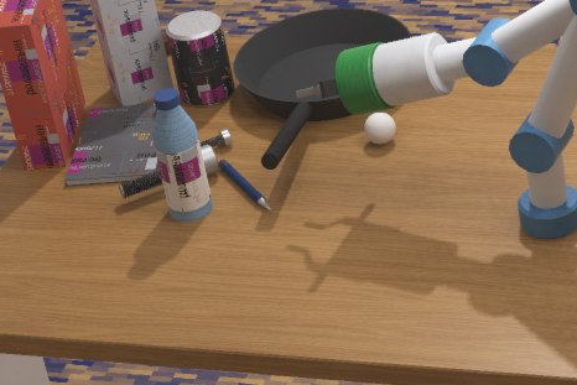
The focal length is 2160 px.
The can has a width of 7 centimetres.
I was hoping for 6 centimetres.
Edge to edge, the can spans 7 centimetres.
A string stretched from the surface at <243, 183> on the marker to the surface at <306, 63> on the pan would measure 30 centimetres.
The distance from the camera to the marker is 267 centimetres.
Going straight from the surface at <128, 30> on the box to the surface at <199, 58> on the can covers 10 centimetres.
